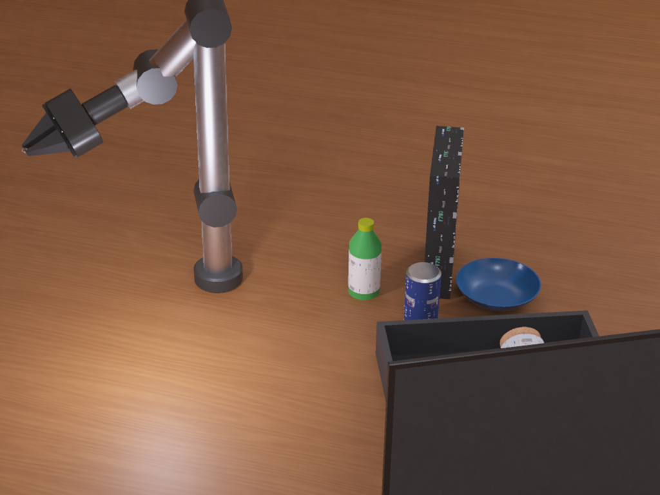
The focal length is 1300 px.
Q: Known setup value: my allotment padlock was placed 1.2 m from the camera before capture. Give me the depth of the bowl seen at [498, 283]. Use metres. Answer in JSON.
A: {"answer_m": 2.64}
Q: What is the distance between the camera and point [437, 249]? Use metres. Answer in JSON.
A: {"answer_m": 2.53}
